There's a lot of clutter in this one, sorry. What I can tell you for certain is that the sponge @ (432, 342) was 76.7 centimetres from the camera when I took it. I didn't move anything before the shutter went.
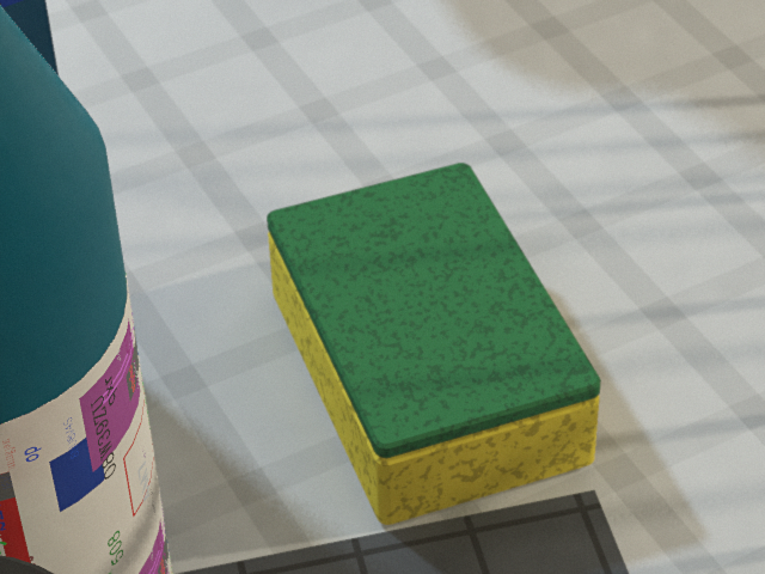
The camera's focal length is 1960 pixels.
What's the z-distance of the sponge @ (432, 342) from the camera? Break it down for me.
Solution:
Depth ≈ 76.7 cm (your figure)
No estimate is needed, so the answer is 76.7 cm.
